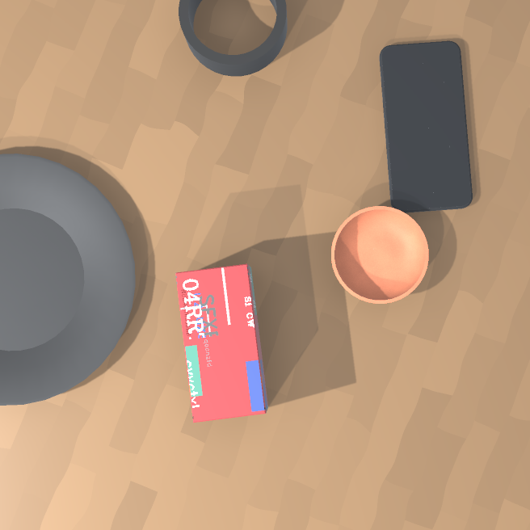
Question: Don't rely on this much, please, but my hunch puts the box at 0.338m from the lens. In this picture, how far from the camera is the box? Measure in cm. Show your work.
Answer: Actual span ≈ 12.3 cm
Endpoints: (212, 268), (231, 417)
Span in pixels = √((231 - 212)² + (417 - 268)²) = 150 px
Focal length ≈ 1170 px
Distance = focal length · actual span / span in pixels = 1170 · 12.3 / 150 = 95.9 cm
